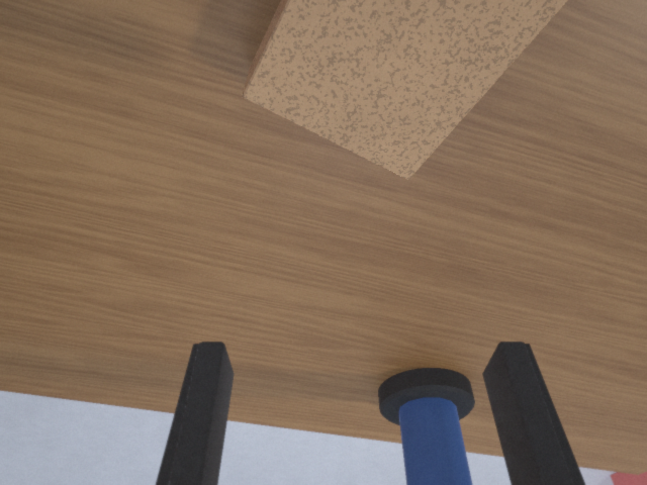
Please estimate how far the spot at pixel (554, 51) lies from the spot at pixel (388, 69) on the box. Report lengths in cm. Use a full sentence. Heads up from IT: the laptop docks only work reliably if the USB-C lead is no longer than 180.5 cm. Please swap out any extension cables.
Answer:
A straight line from the spot at pixel (388, 69) on the box to the spot at pixel (554, 51) would be 8.4 cm long.
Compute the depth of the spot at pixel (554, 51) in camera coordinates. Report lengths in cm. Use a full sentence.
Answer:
The camera is separated from the spot at pixel (554, 51) by 20.5 cm.
